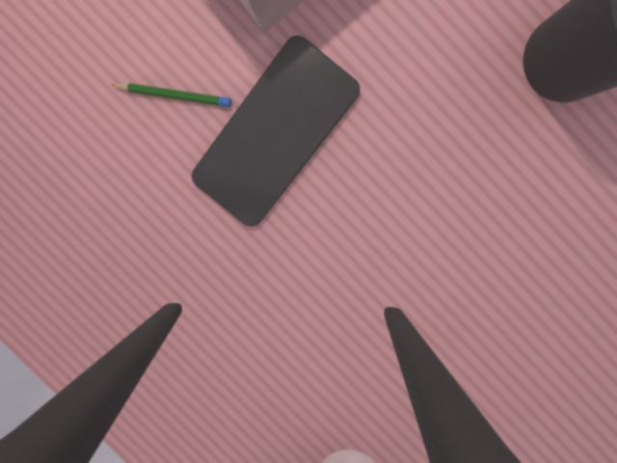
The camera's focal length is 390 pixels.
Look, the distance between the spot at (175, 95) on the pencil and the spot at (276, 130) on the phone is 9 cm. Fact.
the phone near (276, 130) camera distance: 32 cm
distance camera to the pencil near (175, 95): 32 cm
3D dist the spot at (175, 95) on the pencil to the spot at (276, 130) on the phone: 9 cm
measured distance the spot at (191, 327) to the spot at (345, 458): 18 cm
